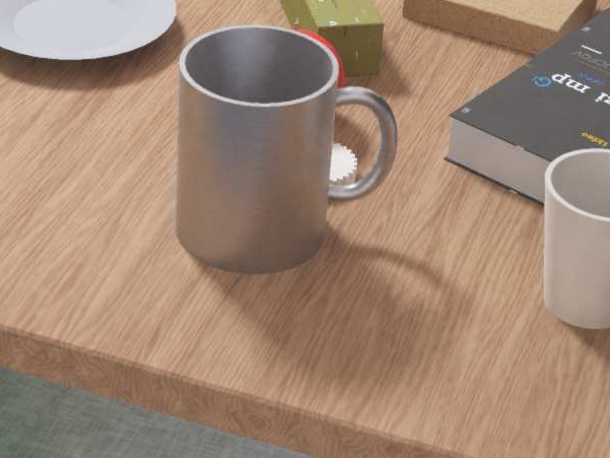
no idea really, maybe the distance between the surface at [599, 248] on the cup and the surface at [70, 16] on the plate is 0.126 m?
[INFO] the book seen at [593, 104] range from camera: 1.091 m
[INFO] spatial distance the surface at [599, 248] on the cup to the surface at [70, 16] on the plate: 0.445 m
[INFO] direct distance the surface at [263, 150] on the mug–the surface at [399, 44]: 0.294 m
